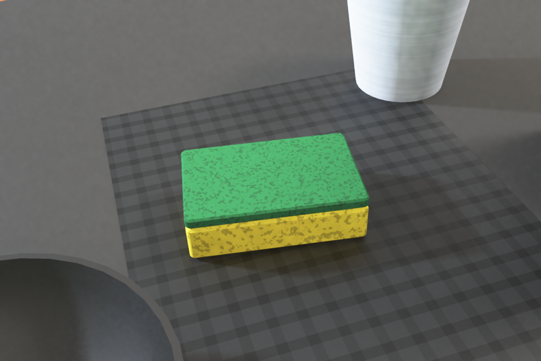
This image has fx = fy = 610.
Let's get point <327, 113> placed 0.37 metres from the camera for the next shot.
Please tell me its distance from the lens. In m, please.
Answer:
0.413
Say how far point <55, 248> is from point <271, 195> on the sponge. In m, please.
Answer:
0.119
